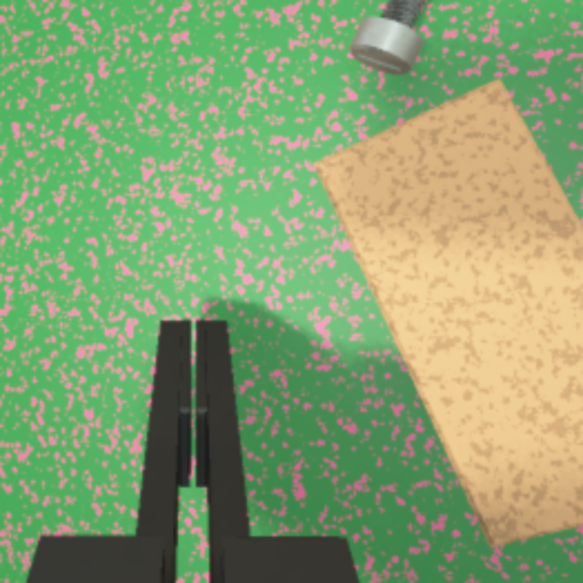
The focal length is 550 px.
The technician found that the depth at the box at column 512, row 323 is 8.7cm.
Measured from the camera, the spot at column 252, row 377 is 13.7cm away.
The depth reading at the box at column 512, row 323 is 8.7cm.
